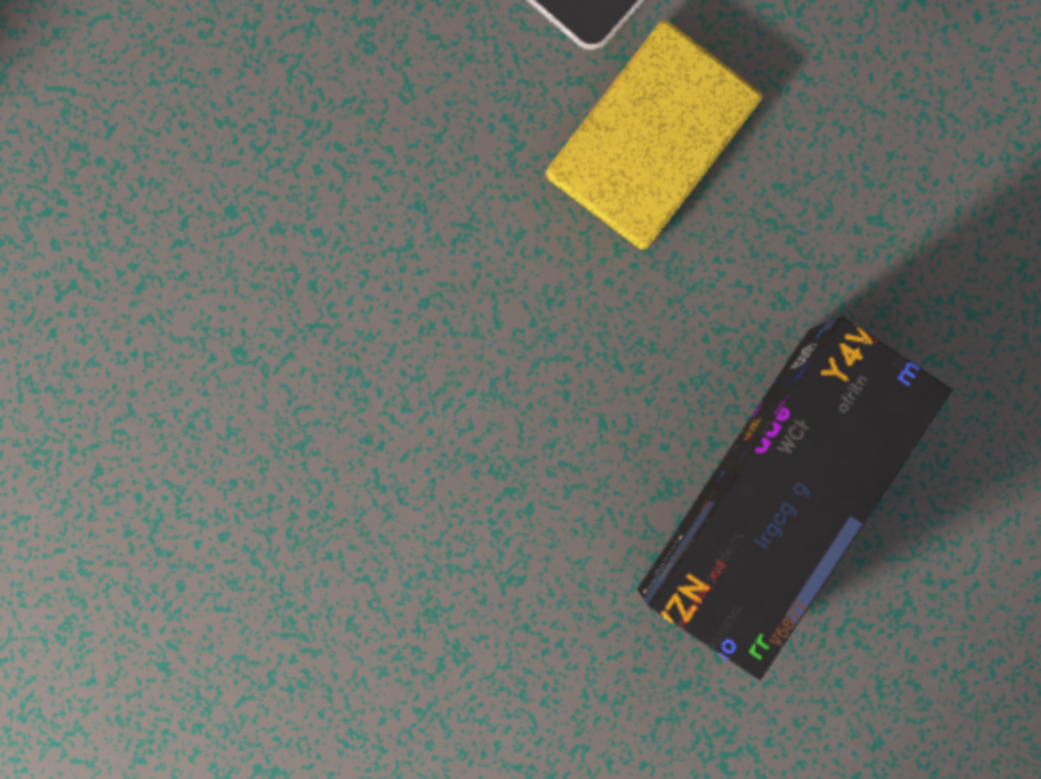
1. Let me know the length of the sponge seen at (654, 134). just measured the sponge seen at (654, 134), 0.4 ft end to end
The true length of the sponge seen at (654, 134), not its pixel size, is 0.4 ft.
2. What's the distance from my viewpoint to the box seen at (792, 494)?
The camera is separated from the box seen at (792, 494) by 6.1 ft.
